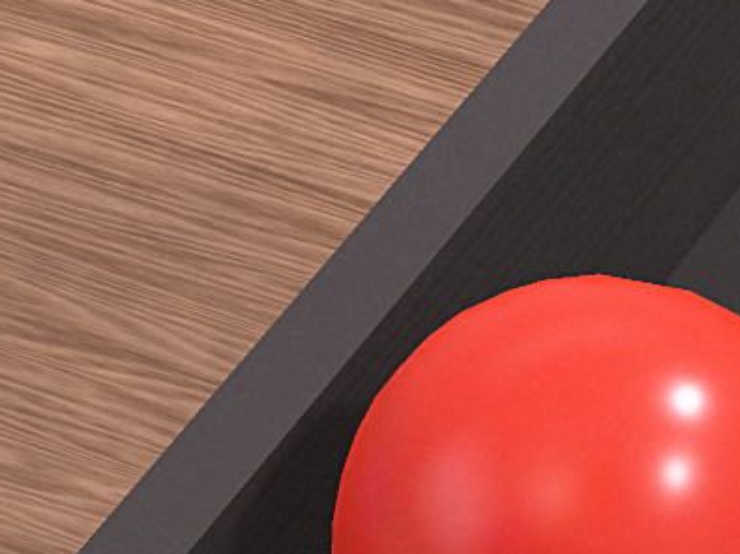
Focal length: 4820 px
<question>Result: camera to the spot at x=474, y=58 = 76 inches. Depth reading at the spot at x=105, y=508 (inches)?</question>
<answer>The depth is 69.1 inches.</answer>
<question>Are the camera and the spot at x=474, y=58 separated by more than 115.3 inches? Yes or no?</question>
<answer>No</answer>
